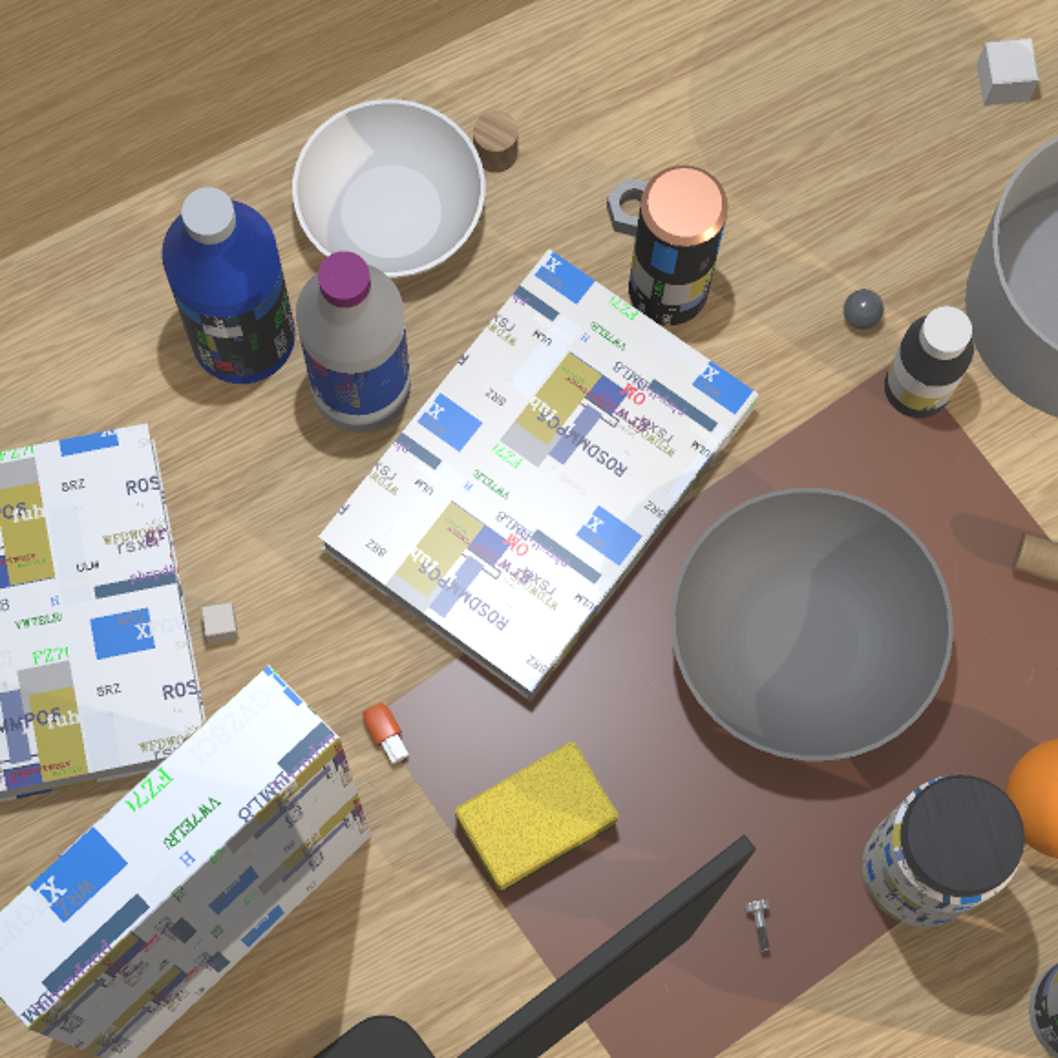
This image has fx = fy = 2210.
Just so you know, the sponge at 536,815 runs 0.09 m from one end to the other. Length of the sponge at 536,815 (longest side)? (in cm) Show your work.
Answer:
Actual span ≈ 9.0 cm (from the question)
So the length is 9.0 cm.
